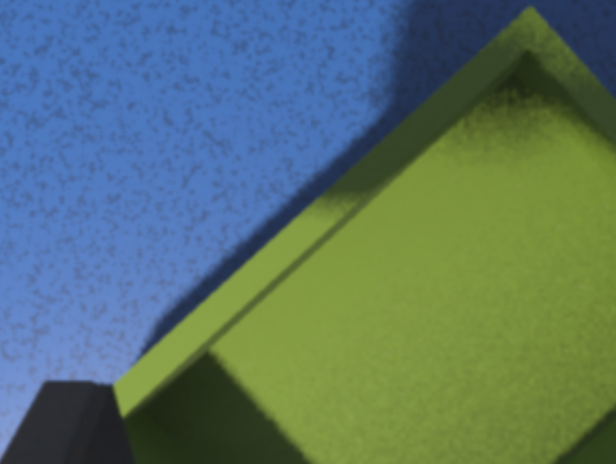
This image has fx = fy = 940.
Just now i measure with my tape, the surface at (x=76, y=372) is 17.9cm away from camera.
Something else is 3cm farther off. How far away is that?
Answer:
20.9cm.
